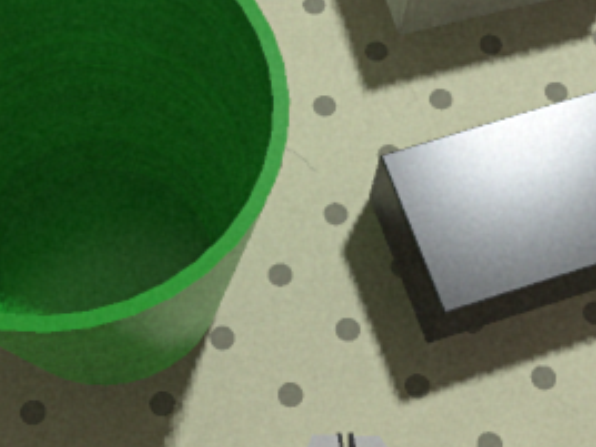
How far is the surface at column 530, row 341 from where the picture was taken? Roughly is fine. About 28 centimetres
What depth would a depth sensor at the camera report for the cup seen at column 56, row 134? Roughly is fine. About 27 centimetres
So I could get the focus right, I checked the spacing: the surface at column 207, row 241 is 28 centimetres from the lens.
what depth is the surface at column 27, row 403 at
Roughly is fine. About 27 centimetres
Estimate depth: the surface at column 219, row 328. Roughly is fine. About 28 centimetres
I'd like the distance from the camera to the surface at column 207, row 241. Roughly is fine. 28 centimetres
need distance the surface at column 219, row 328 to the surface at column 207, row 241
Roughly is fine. About 2 centimetres
